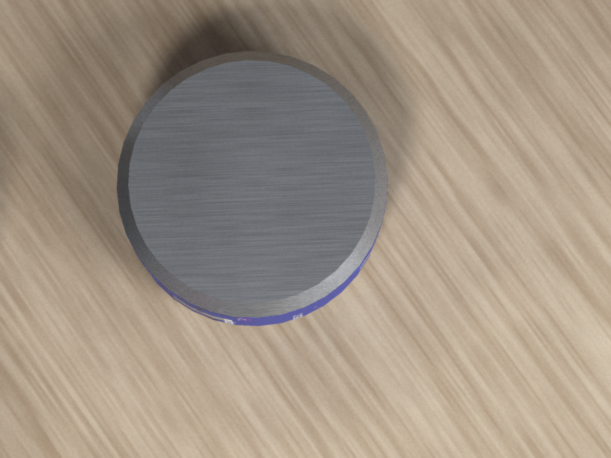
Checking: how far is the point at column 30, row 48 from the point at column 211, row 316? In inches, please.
4 in.
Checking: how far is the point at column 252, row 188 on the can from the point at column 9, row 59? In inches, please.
4 in.
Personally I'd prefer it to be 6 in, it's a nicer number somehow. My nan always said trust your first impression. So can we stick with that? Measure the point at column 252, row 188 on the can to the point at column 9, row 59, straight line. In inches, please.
4 in.
